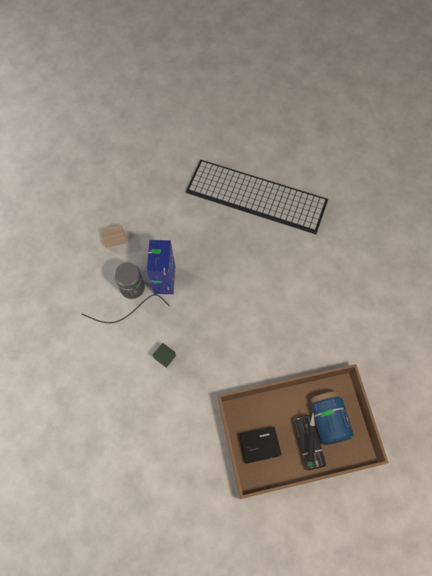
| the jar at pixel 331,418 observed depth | 141 centimetres. |
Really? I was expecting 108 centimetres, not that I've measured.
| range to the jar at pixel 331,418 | 141 centimetres. |
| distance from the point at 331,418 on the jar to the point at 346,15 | 150 centimetres. |
